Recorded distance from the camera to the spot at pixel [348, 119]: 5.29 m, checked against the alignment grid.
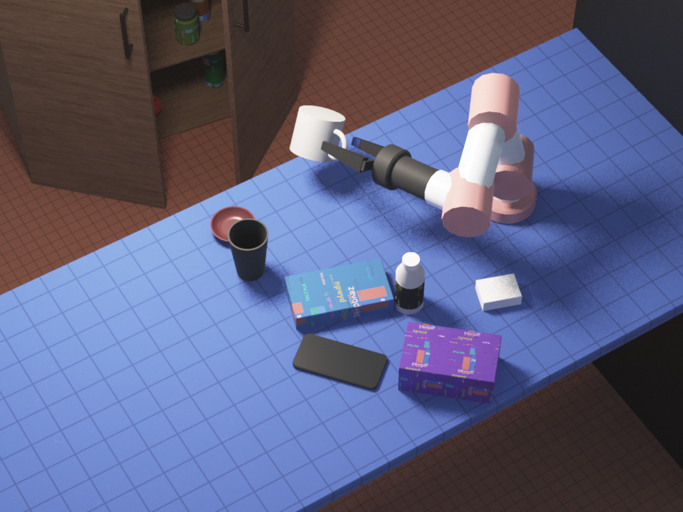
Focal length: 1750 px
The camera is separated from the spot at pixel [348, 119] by 5.29 m.
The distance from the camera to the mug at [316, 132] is 3.62 m.
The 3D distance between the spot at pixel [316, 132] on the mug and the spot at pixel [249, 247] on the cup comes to 0.28 m.
